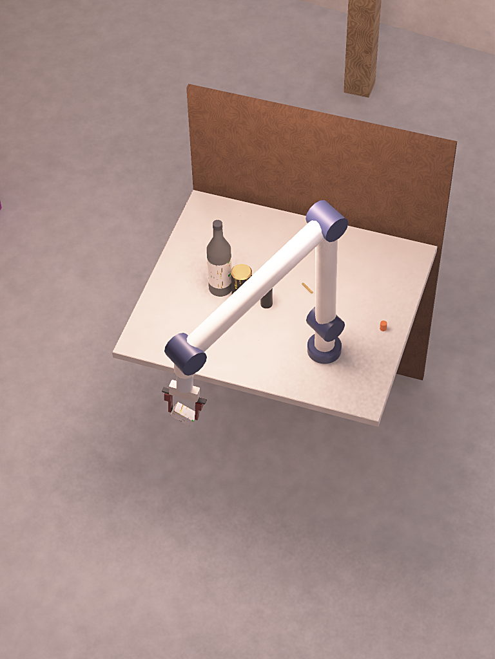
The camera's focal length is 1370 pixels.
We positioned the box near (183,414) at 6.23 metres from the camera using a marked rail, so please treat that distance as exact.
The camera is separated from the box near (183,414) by 6.23 metres.
